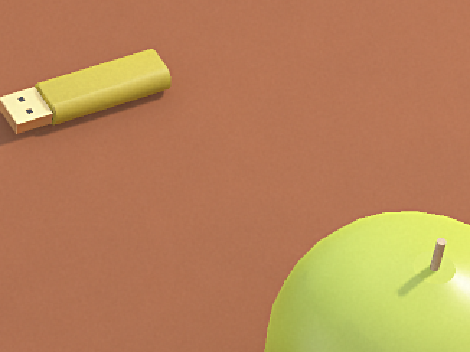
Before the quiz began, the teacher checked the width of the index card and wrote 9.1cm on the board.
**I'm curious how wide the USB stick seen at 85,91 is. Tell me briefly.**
Around 1.4cm, I'd say.

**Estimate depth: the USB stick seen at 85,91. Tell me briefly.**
That's 81.1cm.

